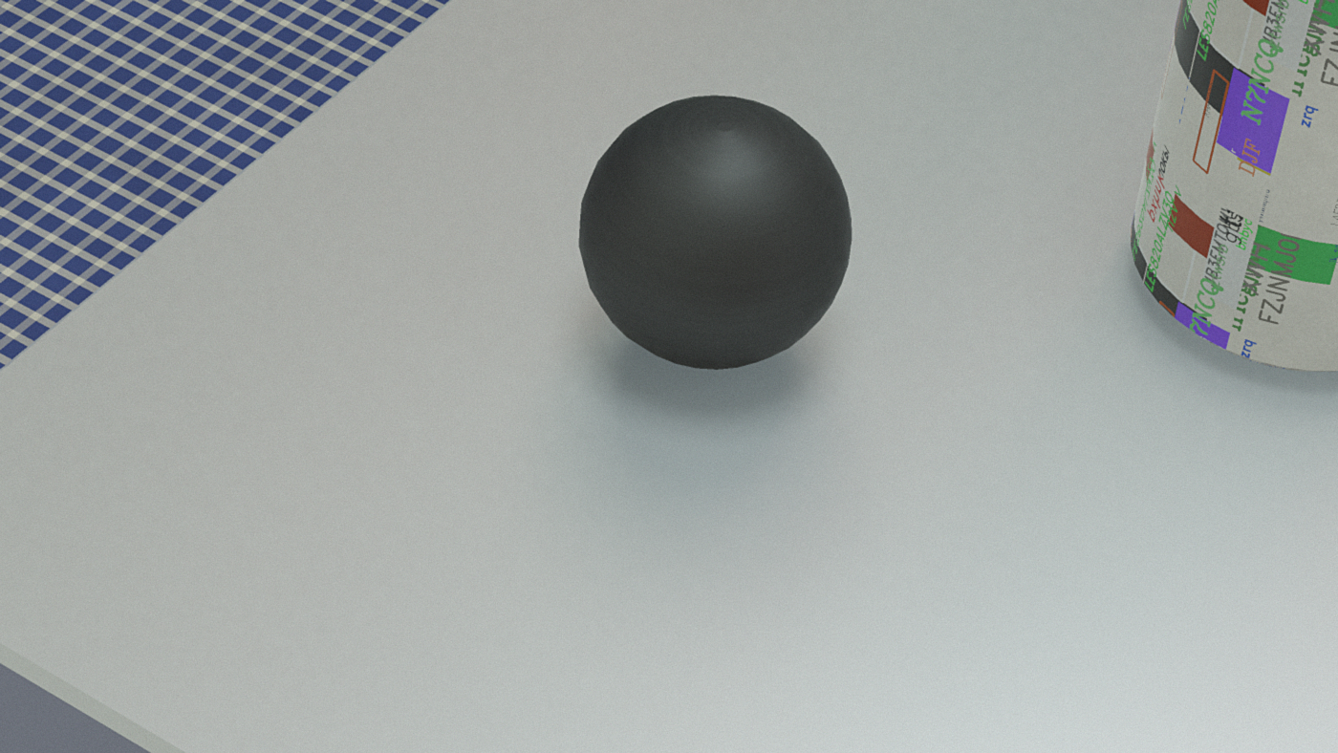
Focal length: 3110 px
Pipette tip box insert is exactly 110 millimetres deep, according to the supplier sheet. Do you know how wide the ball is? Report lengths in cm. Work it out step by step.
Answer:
Depth ~ 53.3 cm
Opposite edges: (612, 144), (818, 321)
Size in pixels = sqrt((818 - 612)**2 + (321 - 144)**2) = 272 px
True size = depth * size in pixels / focal length = 53.3 * 272 / 3110 = 4.7 cm
